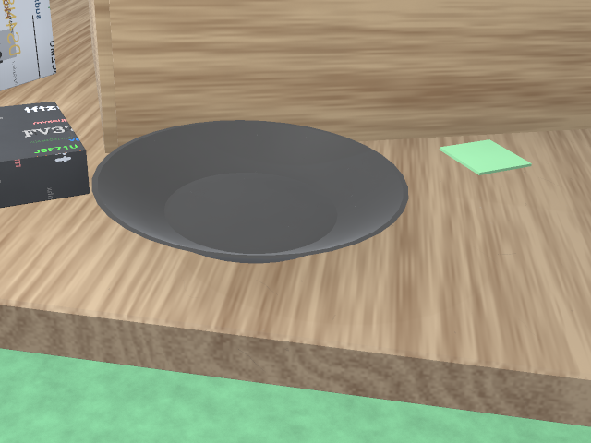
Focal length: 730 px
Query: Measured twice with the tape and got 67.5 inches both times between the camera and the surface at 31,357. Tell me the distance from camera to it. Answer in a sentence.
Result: The distance from the camera to the surface at 31,357 is 67.5 inches.
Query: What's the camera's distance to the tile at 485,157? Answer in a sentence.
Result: Measured from the camera, the tile at 485,157 is 20.5 inches away.
